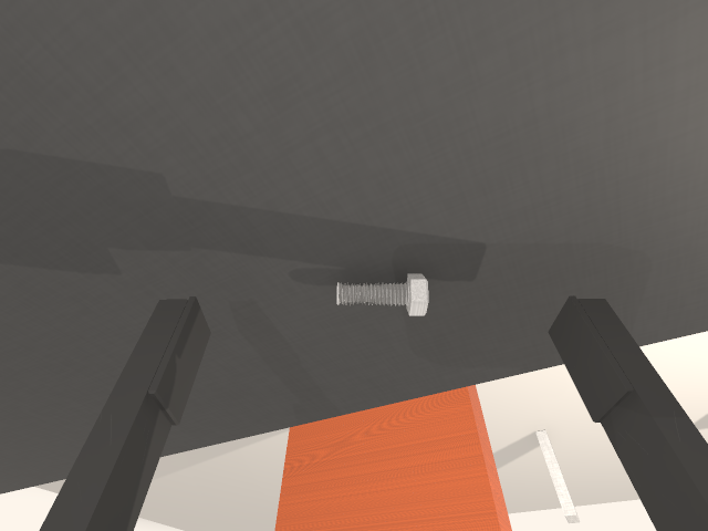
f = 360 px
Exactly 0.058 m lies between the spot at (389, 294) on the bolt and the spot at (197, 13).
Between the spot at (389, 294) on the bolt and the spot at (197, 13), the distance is 0.058 m.
